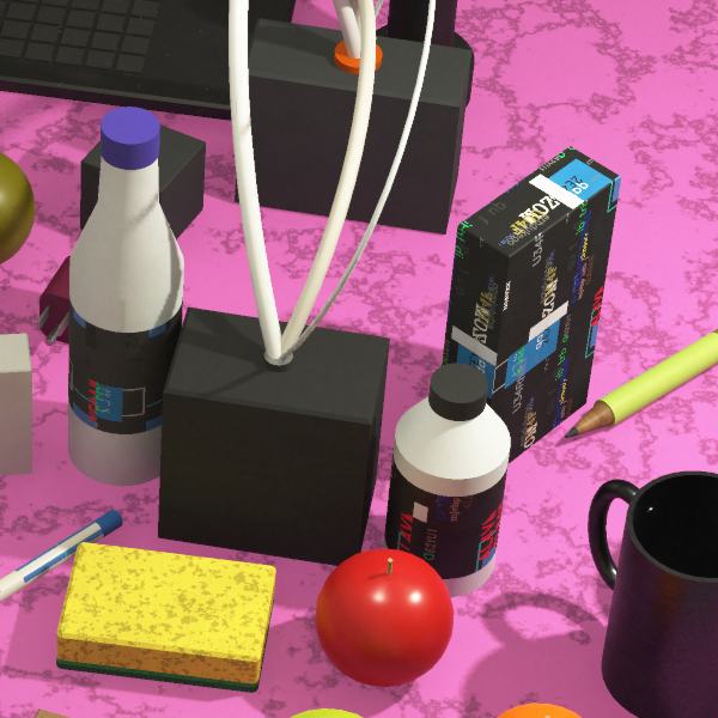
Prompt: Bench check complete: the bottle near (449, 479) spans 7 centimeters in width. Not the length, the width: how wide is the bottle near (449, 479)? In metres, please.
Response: 0.07 meters

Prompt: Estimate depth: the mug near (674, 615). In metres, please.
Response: ~2 meters

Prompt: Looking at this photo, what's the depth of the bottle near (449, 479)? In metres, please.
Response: ~2.06 meters

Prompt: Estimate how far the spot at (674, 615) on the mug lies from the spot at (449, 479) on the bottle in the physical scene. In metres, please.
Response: ~0.16 meters

